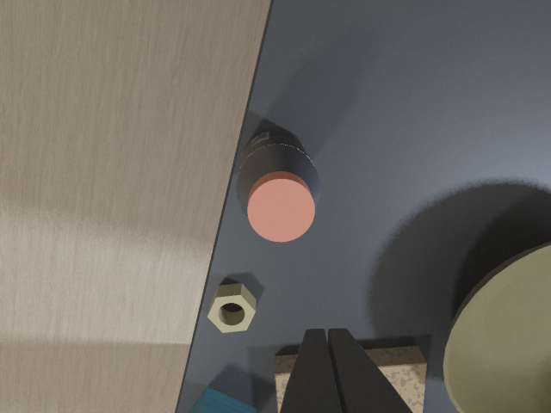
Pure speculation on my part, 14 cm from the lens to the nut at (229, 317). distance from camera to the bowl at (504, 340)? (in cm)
32.2 centimetres
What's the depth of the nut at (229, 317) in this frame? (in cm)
30.1 centimetres
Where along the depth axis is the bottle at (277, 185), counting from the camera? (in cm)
16.5 centimetres
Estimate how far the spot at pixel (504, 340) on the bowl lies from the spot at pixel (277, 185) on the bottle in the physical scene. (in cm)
27.6 centimetres
